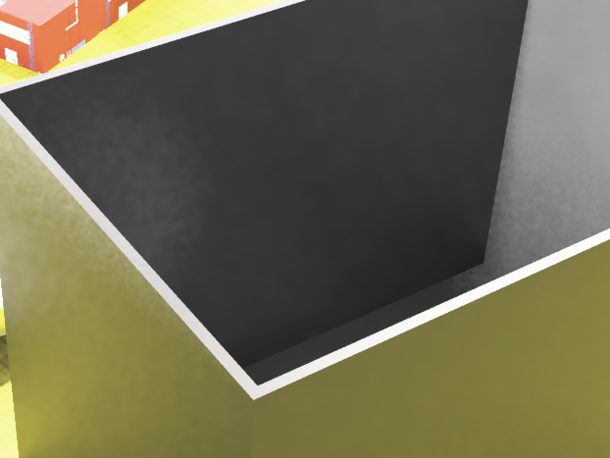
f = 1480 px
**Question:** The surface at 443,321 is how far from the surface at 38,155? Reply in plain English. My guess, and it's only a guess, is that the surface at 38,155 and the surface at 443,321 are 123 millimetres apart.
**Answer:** 169 millimetres

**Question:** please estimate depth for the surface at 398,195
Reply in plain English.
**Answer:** 780 millimetres.

